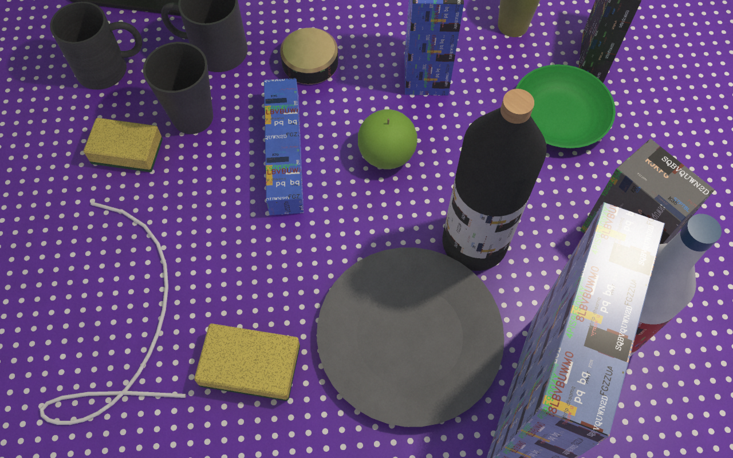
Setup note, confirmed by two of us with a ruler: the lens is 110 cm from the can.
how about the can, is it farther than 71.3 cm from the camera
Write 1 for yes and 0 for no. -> 1
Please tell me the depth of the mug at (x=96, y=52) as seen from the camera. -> The depth is 104.9 cm.
